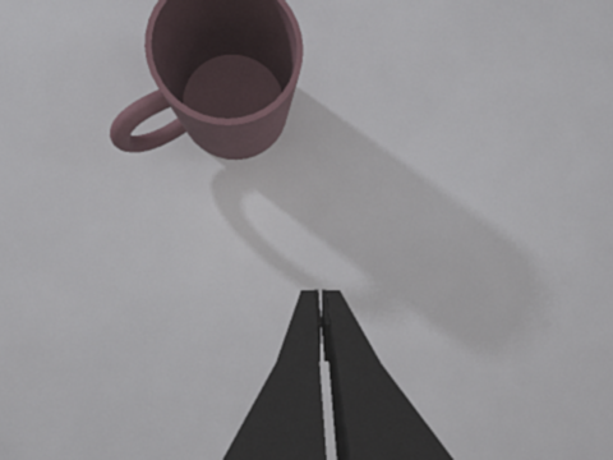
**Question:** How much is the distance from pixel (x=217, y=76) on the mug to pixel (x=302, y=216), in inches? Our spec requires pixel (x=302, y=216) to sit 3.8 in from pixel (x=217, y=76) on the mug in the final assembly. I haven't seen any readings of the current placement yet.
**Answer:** 4.3 in

